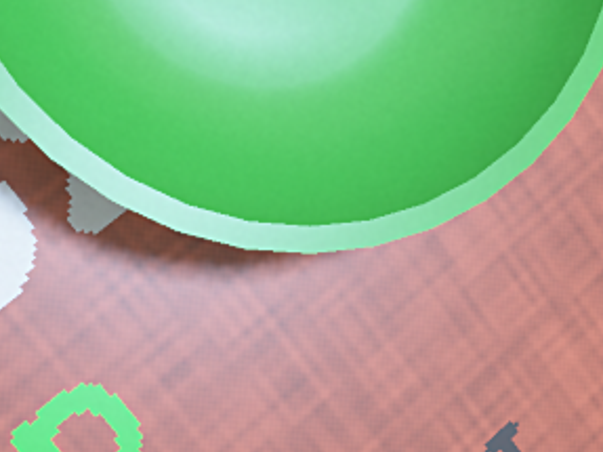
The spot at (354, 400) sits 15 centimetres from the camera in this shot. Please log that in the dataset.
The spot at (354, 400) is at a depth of 15 centimetres.
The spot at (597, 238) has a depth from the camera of 16.3 centimetres.
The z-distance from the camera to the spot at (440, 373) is 15.4 centimetres.
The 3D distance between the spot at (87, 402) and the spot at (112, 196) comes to 3.4 centimetres.
